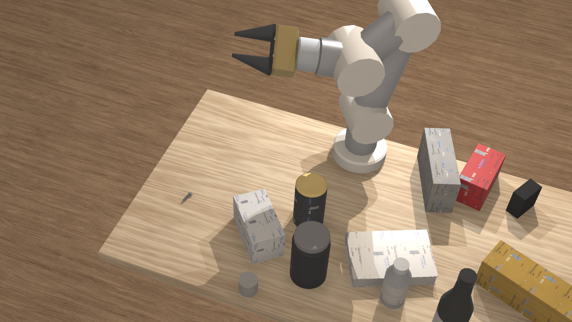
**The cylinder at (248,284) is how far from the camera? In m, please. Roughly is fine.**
1.4

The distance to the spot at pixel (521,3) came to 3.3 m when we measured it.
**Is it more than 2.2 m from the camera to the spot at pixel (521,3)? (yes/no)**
yes

